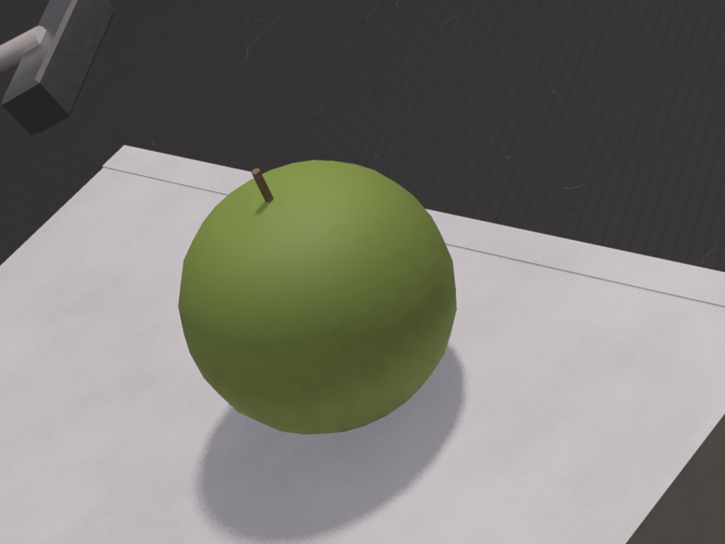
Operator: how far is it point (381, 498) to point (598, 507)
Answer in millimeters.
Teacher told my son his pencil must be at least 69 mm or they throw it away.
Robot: 65 mm
